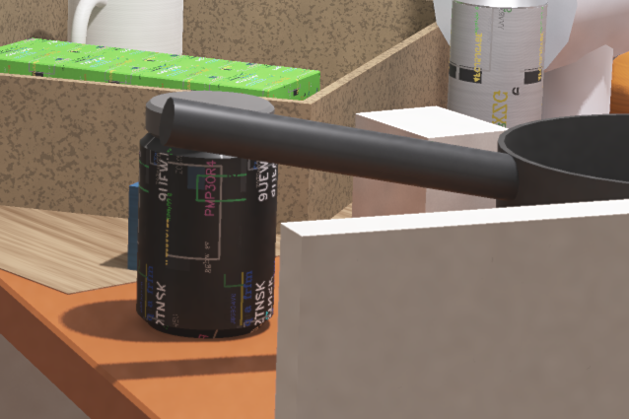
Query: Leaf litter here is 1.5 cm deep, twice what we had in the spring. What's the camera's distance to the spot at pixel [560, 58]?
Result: 148.4 cm
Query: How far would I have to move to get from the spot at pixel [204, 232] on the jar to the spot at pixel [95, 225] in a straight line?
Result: 23.6 cm
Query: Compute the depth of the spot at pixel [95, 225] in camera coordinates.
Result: 144.5 cm
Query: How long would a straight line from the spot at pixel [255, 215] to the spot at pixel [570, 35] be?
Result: 31.3 cm
